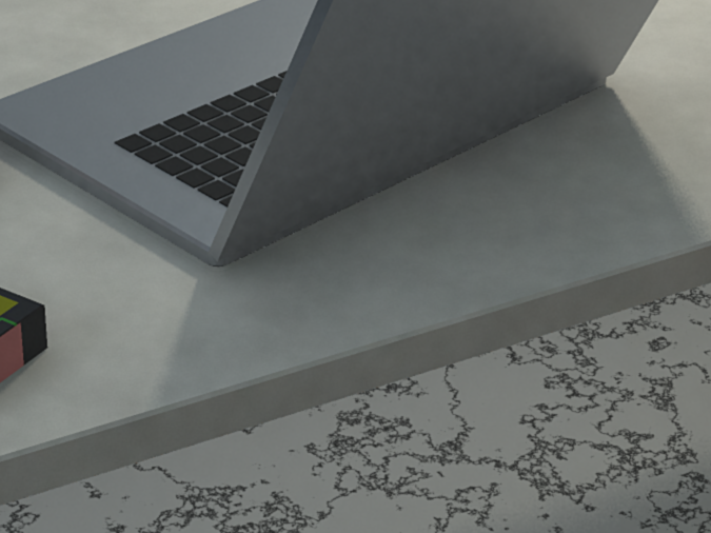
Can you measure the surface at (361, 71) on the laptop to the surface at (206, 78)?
approx. 260 millimetres
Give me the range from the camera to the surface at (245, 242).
approx. 1117 millimetres
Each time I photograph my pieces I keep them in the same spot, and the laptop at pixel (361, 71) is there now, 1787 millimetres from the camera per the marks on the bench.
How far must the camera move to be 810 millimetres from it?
977 millimetres
